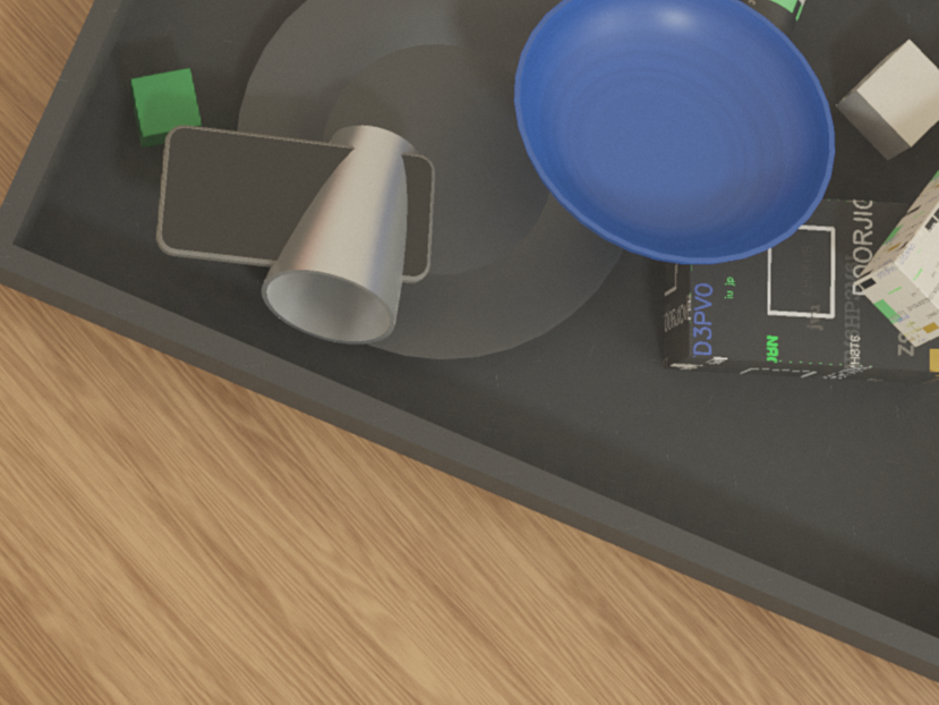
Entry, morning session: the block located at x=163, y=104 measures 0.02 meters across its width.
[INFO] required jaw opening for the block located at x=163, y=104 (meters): 0.02
